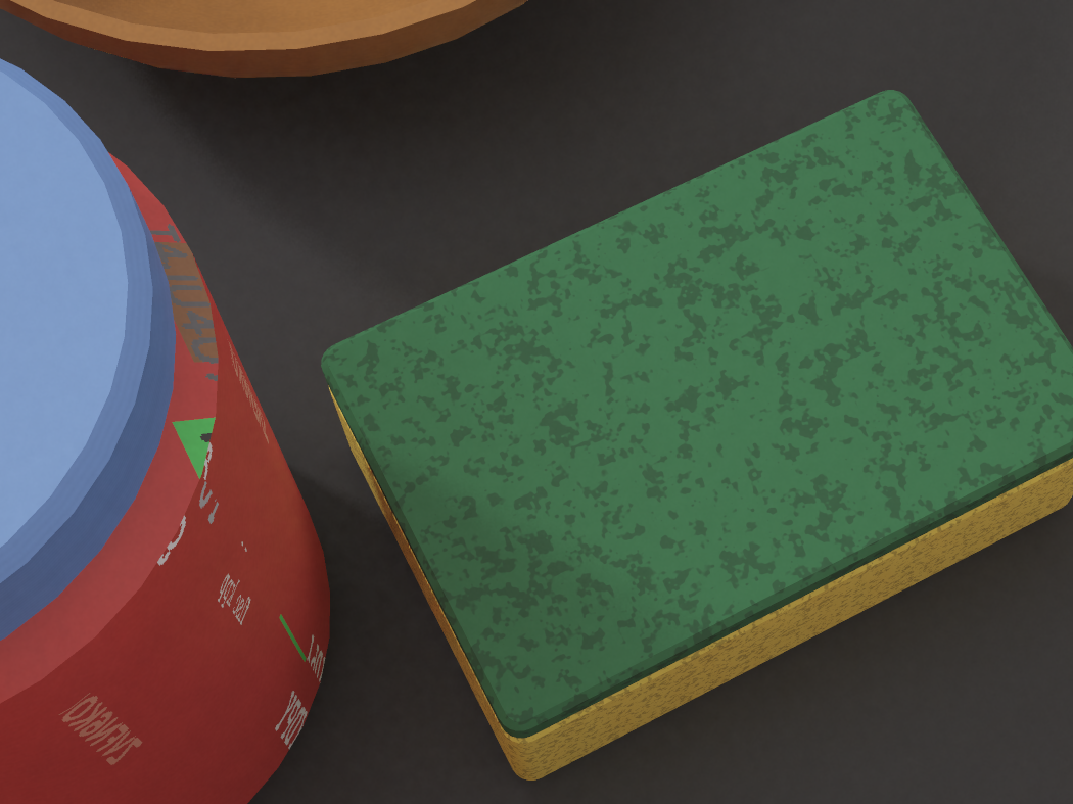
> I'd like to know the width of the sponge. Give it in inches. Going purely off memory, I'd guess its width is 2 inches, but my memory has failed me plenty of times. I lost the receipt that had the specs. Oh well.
2.7 inches
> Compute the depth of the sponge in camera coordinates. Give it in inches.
11.1 inches
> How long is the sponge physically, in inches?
3.8 inches
